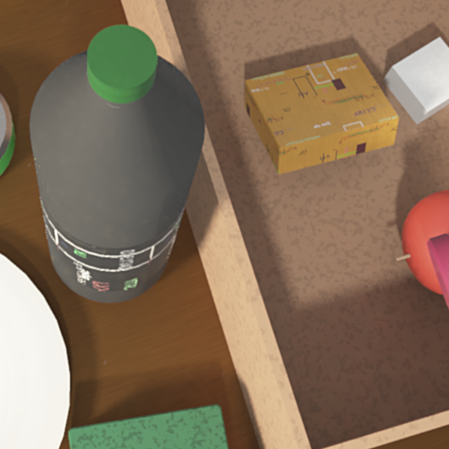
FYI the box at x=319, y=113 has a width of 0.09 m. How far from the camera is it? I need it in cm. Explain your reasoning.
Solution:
Actual size = 9.0 cm (given)
Edges: (256, 128), (385, 95)
Size in the image = sqrt((385 - 256)^2 + (128 - 95)^2) = 133 px
Focal length: about 980 px
Distance from the camera = focal length * actual size / size in the image = 980 * 9.0 / 133 = 66.3 cm
